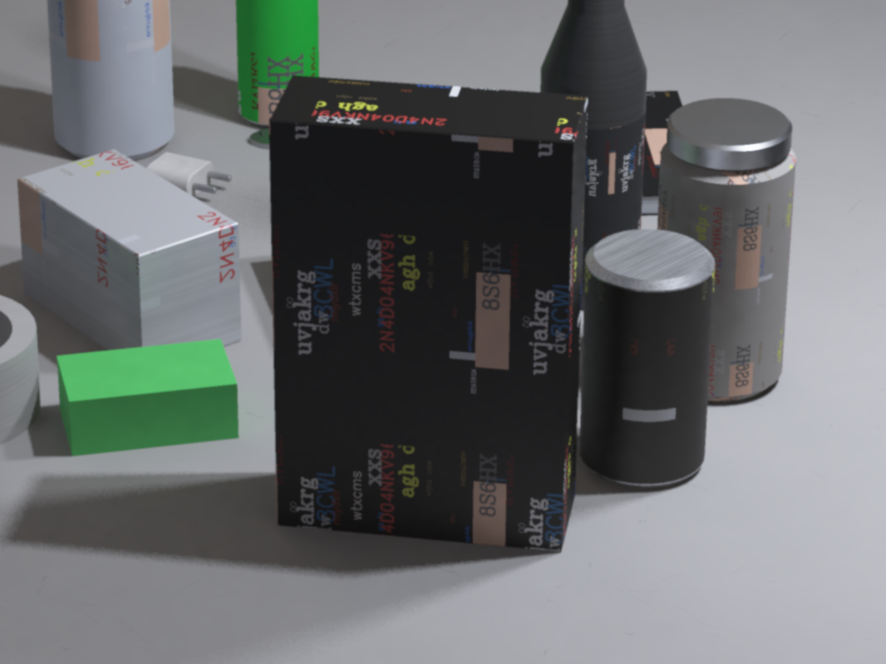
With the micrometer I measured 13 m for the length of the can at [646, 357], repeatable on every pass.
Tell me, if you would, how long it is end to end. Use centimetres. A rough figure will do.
That 13 m doesn't fit this picture. I'd estimate 13 centimeters.

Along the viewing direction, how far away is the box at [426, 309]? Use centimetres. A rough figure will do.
155 centimeters or so.

